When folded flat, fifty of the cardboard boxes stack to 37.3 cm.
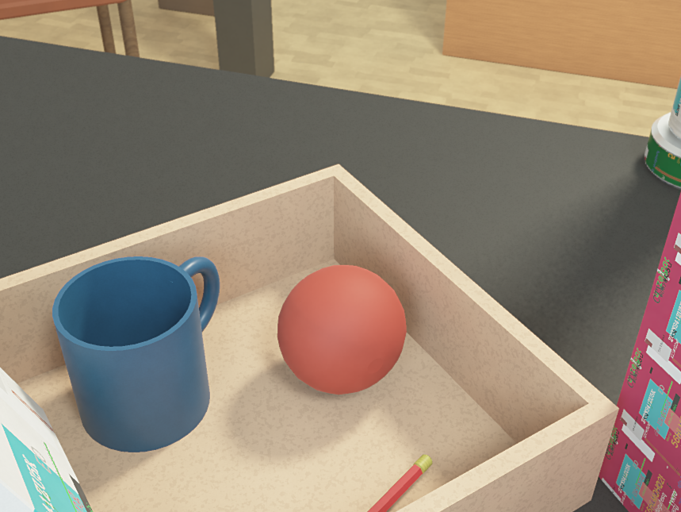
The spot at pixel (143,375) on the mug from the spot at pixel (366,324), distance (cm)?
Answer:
Approximately 12.4 centimetres.
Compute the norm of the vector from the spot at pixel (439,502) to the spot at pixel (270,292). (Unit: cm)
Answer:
Approximately 25.2 centimetres.
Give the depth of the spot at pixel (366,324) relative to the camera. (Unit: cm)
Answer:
Approximately 48.6 centimetres.
